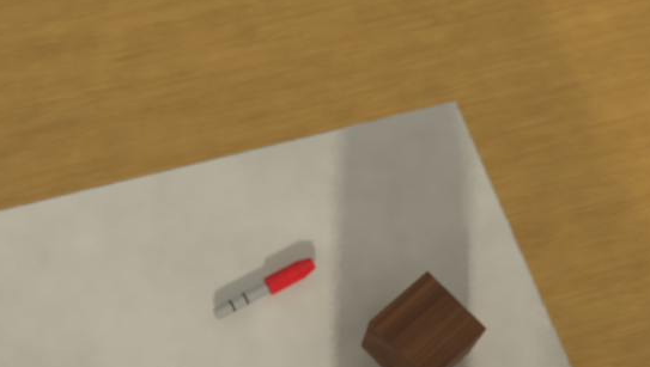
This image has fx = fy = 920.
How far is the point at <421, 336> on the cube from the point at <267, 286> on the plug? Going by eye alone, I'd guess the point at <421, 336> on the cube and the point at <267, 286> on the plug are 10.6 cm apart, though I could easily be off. about 8.2 cm
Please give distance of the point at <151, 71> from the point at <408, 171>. about 110.8 cm
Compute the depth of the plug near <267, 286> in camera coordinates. about 45.1 cm
